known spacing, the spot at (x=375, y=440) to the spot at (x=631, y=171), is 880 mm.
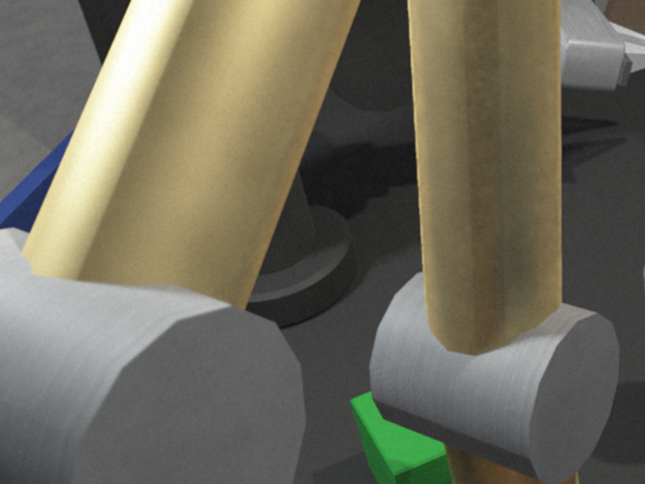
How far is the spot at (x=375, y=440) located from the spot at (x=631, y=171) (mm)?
880 mm

